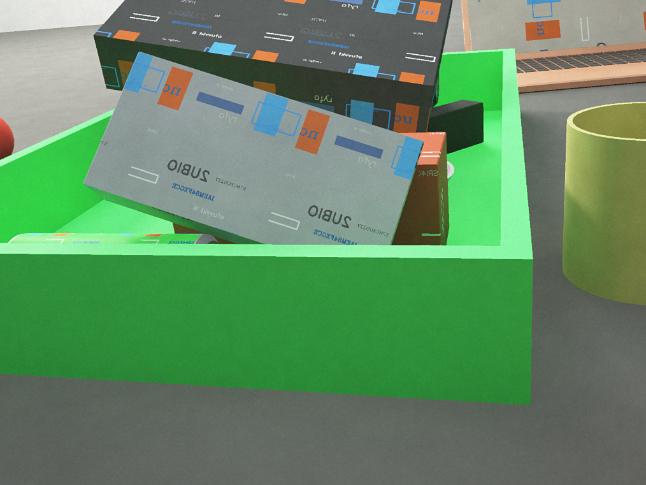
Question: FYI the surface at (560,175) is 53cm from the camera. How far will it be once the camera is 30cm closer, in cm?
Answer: 23

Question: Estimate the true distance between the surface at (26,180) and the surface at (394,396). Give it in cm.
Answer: 32.6

